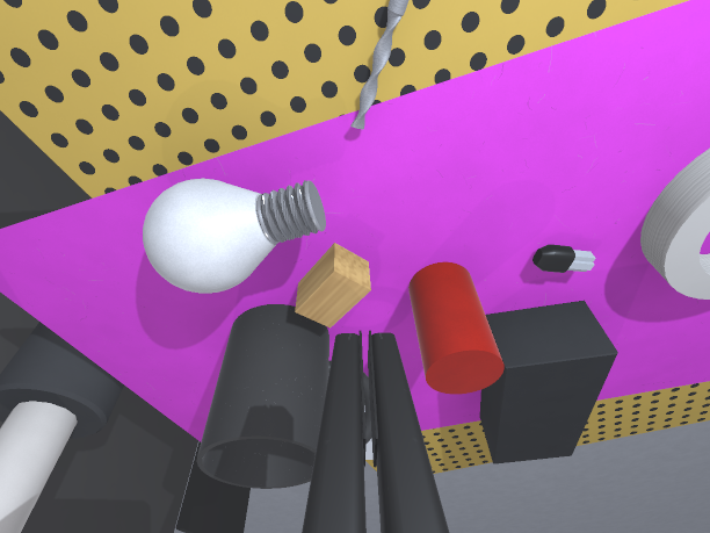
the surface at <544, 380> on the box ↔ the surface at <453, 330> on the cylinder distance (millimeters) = 101
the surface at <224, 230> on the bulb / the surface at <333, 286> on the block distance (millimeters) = 75
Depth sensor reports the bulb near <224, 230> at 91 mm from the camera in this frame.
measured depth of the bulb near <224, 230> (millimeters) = 91
